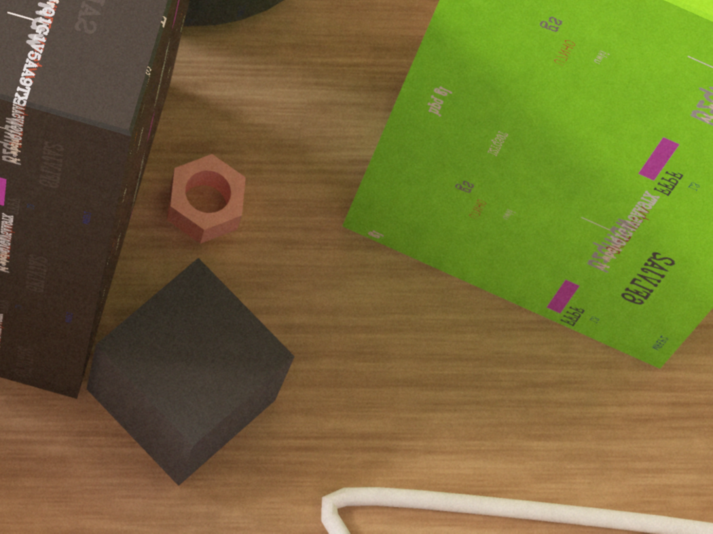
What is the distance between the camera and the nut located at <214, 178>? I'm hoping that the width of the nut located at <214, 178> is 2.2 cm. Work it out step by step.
True size ~ 1.9 cm
Endpoints: (170, 195), (242, 202)
Apparent size = sqrt((242 - 170)**2 + (202 - 195)**2) = 72 px
Focal length ~ 2510 px
Depth = focal length * true size / apparent size = 2510 * 1.9 / 72 = 66.2 cm
